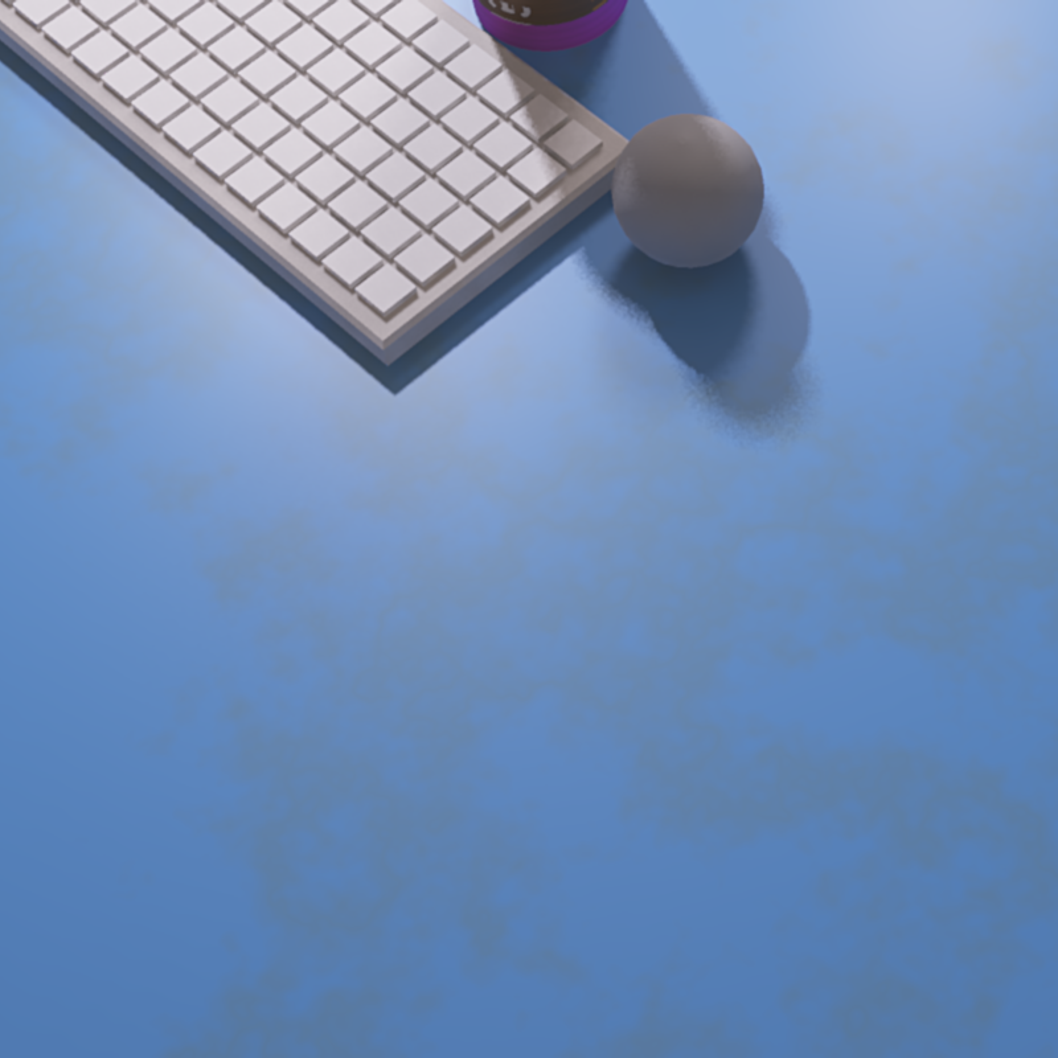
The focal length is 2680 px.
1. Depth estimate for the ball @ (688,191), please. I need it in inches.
about 38.1 inches
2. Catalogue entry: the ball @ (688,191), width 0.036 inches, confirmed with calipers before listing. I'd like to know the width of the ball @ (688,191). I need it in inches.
About 2.2 inches, going by the photo. Is 0.036 inches a typo?
